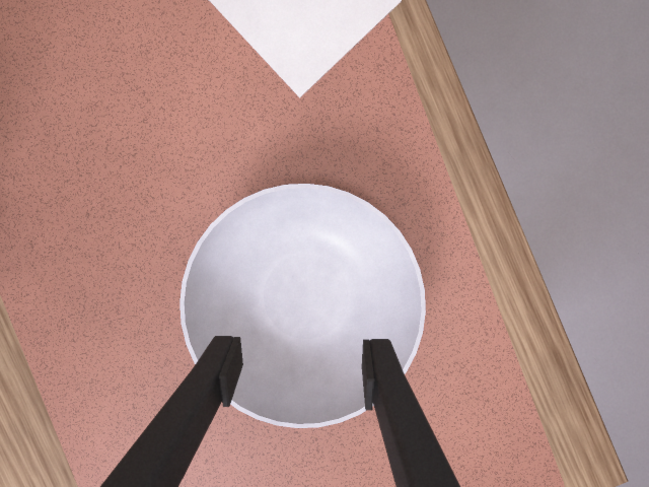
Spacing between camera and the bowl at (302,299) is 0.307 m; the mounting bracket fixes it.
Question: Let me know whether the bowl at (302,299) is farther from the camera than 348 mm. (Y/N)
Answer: N

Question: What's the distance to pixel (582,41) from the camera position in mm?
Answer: 1232 mm from the camera.

